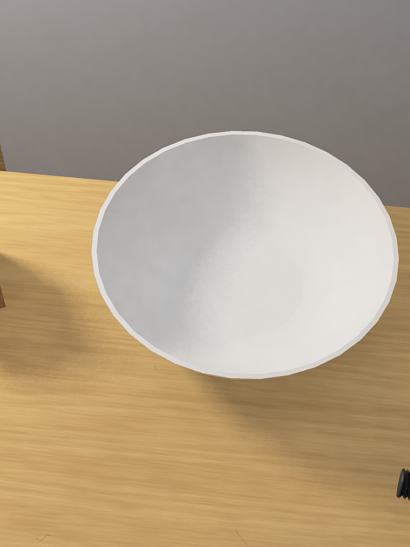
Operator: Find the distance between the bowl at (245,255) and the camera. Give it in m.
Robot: It's about 0.671 m away.
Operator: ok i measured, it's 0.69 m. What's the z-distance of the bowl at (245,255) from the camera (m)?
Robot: 0.69 m, as you mentioned.
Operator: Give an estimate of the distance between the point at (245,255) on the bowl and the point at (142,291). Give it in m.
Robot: I get 0.078 m.
